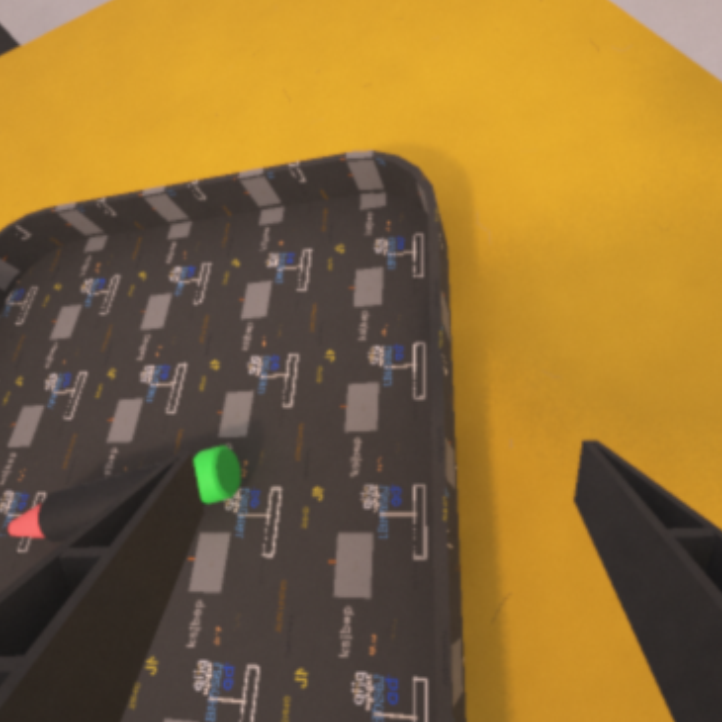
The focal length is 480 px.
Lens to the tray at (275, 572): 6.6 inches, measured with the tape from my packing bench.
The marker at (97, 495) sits 7.1 inches from the camera.
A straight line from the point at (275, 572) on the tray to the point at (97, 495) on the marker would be 2.7 inches long.
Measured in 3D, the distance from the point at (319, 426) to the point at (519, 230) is 4.4 inches.
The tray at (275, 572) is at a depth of 6.6 inches.
